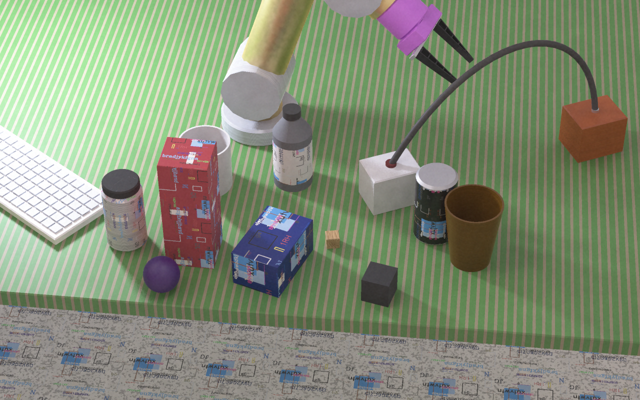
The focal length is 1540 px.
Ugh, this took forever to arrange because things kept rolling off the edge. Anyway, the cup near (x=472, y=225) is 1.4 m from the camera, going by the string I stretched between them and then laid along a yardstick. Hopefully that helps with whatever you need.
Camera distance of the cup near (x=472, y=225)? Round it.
1.4 m.
